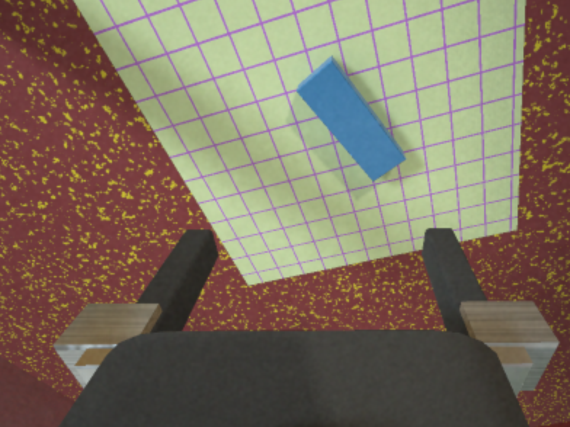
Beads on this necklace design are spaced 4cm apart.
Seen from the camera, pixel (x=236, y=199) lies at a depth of 29.3cm.
